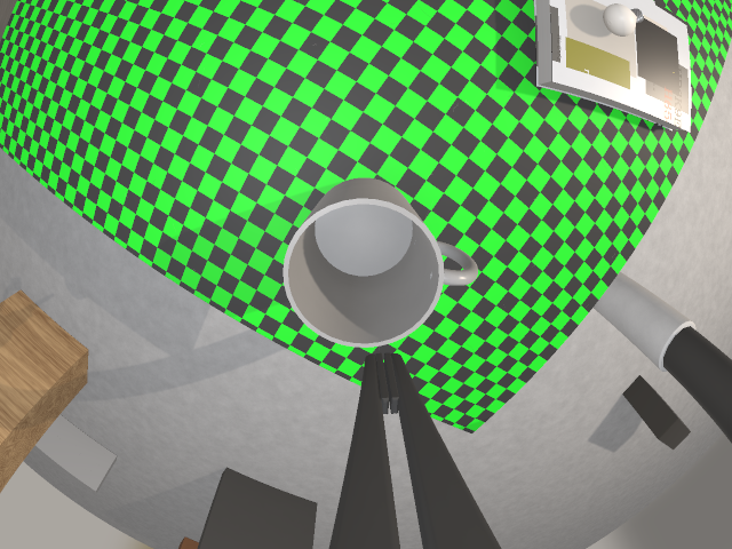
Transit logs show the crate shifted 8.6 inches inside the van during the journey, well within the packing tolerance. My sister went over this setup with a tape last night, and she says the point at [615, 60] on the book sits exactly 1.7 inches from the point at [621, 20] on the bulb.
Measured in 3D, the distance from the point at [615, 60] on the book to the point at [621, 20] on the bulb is 1.7 inches.
